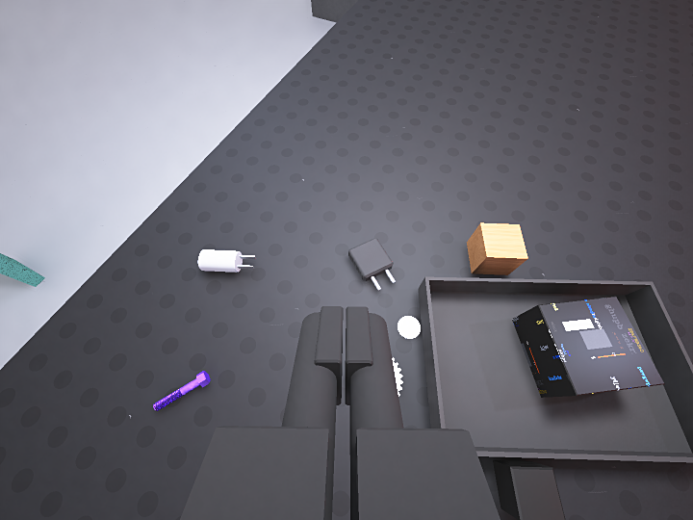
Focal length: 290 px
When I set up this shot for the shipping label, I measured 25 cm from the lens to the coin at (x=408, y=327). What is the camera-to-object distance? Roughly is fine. 25 cm
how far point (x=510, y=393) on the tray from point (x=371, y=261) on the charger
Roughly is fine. roughly 15 cm
